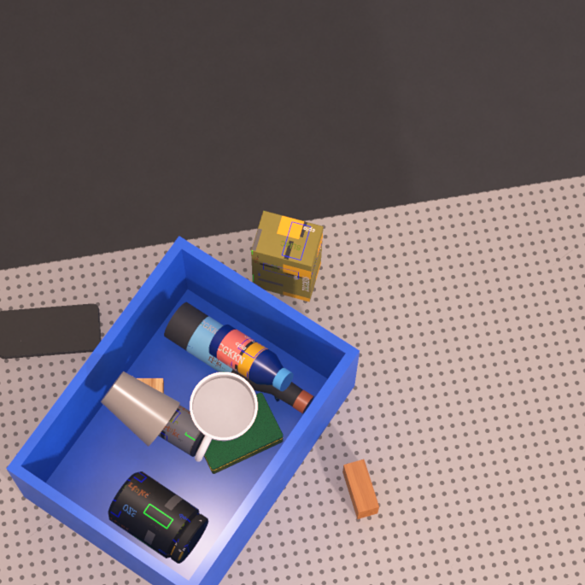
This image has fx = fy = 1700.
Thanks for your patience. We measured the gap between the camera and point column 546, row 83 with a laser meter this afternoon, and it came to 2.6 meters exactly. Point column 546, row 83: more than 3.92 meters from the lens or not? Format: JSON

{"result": false}

